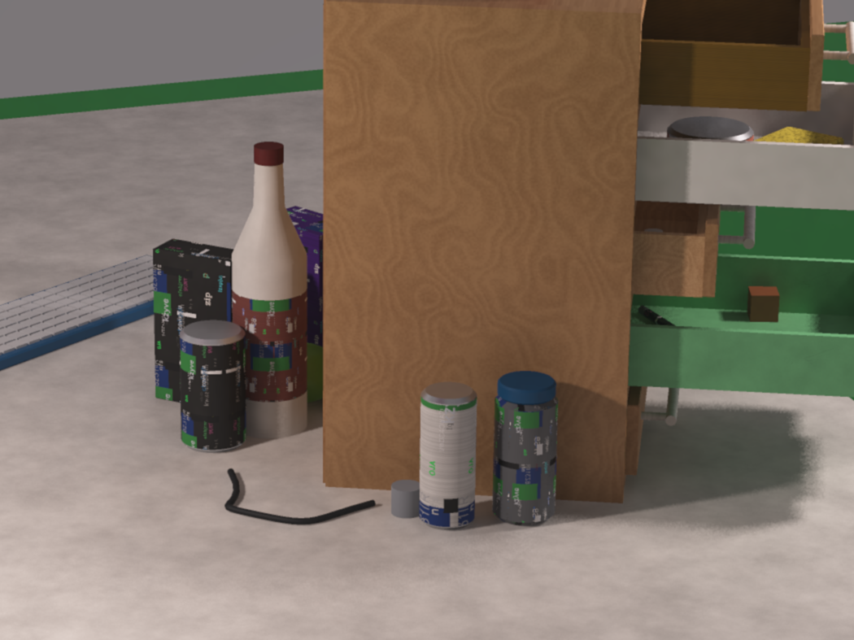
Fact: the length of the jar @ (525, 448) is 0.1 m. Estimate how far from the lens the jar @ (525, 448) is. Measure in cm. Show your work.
Physical span ≈ 10.0 cm (as stated)
Endpoints: (522, 525), (527, 371)
Span in the image = √((527 − 522)² + (525 − 371)²) = 154 px
Focal length ≈ 2980 px
Depth = focal length × physical span / span in the image = 2980 × 10.0 / 154 = 193.5 cm
